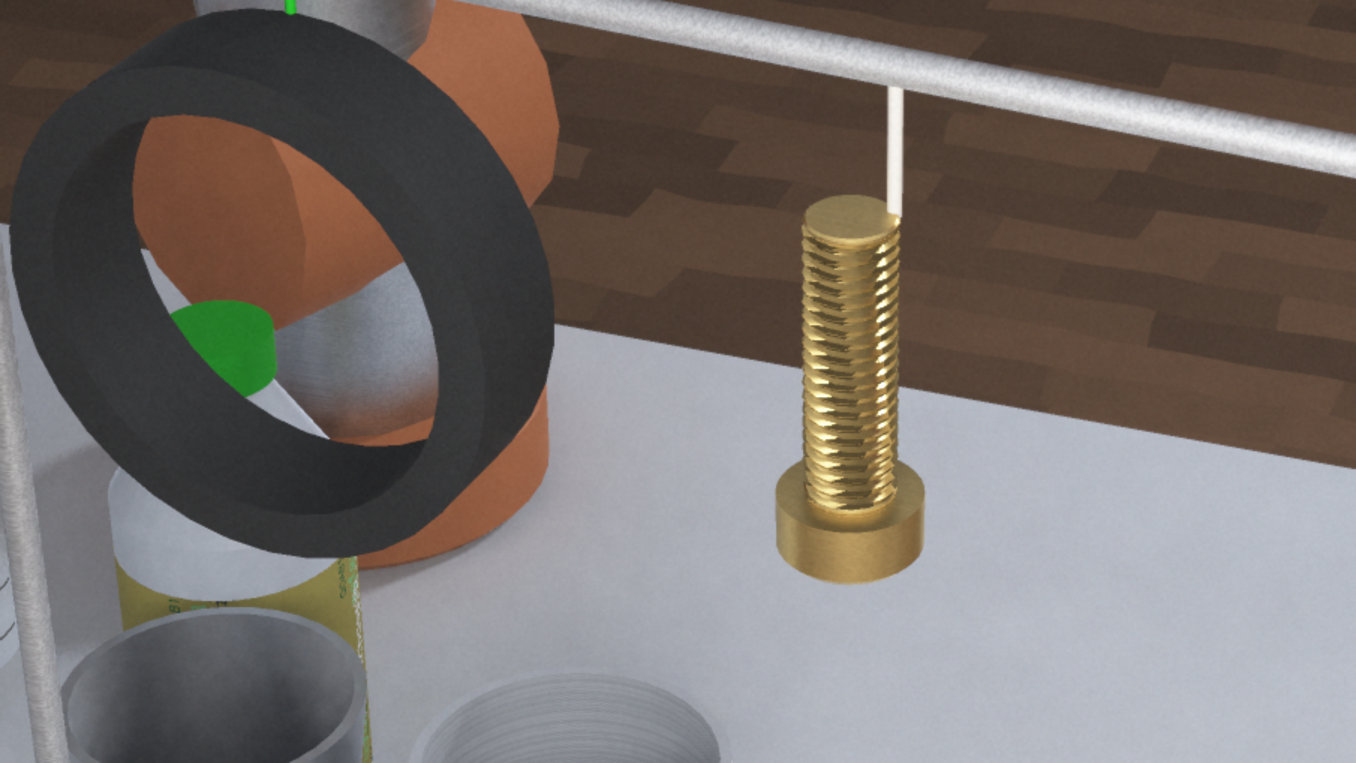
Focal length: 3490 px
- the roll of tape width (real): 9 centimeters
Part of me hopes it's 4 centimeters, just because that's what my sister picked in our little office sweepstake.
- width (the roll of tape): 9 centimeters
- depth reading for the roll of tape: 62 centimeters
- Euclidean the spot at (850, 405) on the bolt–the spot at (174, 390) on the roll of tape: 13 centimeters
